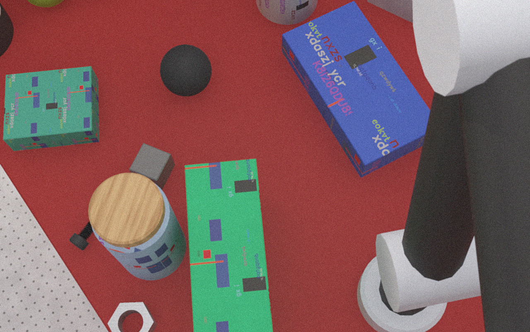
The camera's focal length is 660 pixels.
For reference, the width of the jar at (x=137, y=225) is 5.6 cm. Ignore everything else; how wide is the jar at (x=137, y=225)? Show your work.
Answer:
Actual size = 5.6 cm (as stated)
Answer: 5.6 cm
